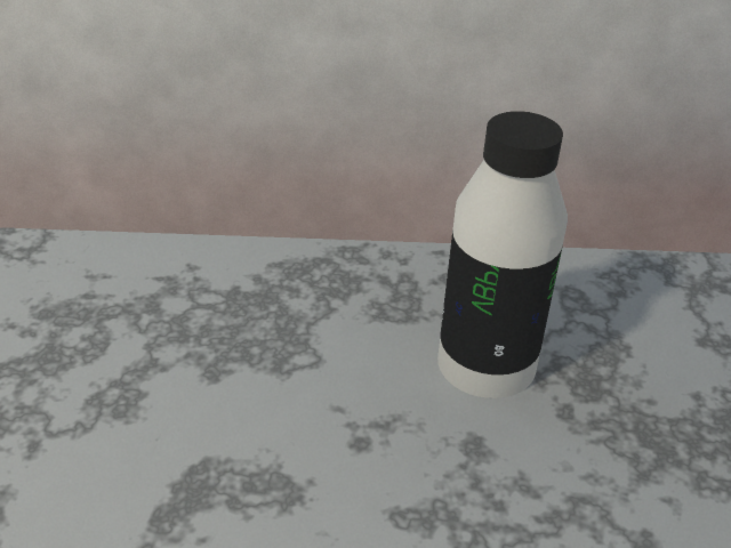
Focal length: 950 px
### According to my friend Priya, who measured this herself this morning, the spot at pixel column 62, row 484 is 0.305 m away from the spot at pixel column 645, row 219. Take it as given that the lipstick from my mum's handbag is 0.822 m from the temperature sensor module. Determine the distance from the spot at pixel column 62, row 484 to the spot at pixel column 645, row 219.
0.305 m

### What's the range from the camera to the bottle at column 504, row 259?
0.296 m

